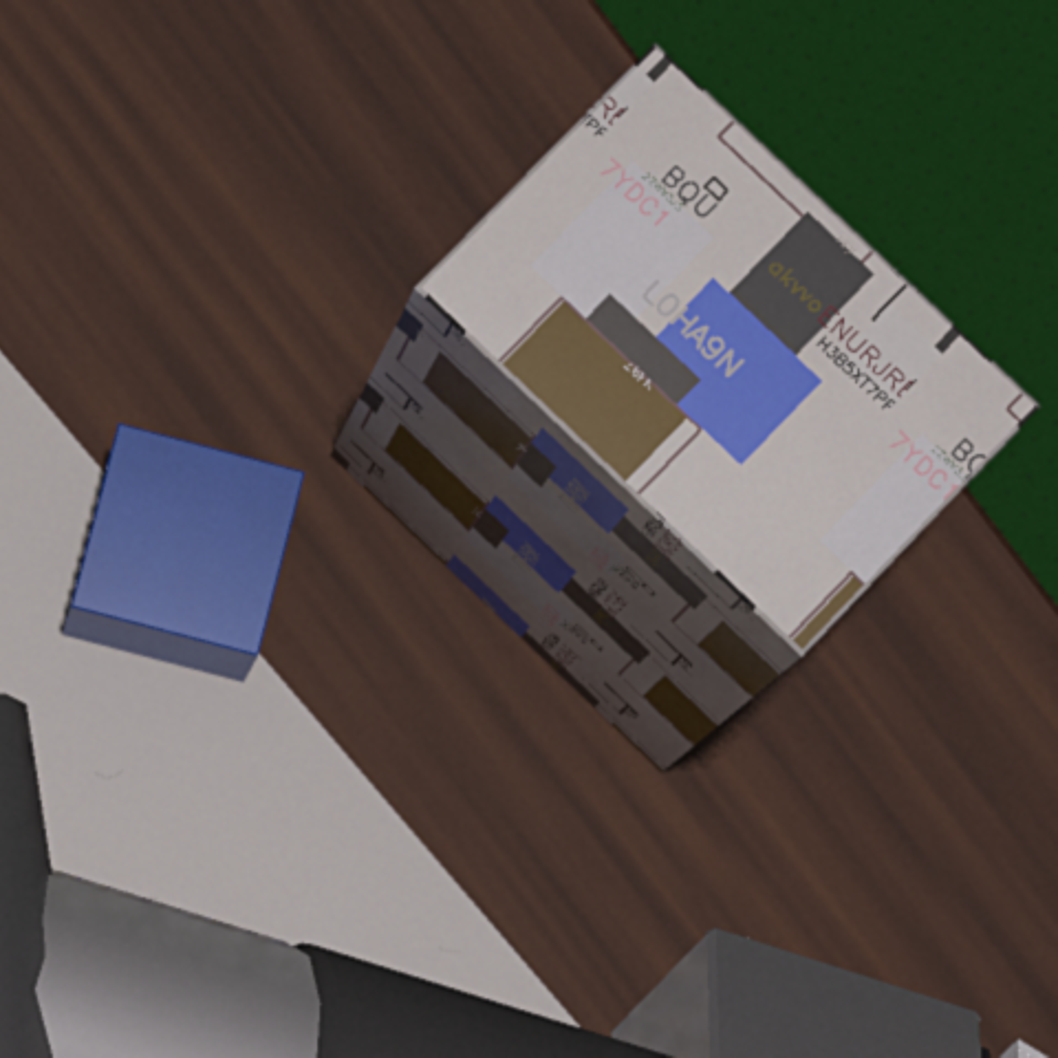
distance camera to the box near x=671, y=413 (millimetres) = 1006
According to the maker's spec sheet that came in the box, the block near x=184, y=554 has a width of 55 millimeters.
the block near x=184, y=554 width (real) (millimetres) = 55
